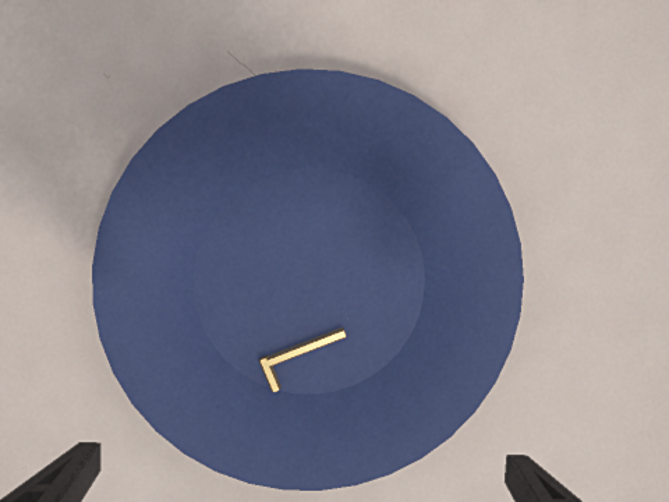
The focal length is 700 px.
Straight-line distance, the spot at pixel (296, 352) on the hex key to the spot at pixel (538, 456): 10.4 cm.
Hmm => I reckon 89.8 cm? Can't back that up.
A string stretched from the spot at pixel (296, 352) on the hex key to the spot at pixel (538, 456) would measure 10.4 cm.
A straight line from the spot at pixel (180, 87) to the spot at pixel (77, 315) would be 9 cm long.
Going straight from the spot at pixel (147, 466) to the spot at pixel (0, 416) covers 5.6 cm.
